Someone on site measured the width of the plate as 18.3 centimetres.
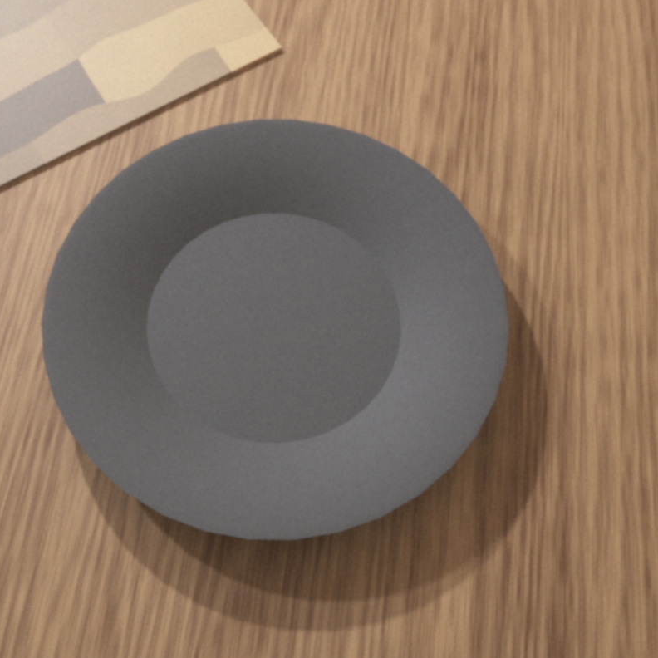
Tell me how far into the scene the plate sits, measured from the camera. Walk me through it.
Physical size ≈ 18.3 cm (your figure)
Opposite edges: (41, 329), (508, 329)
Size in pixels = 508 - 41 = 467 px
Focal length ≈ 990 px
Depth = focal length * physical size / size in pixels = 990 * 18.3 / 467 = 38.8 cm
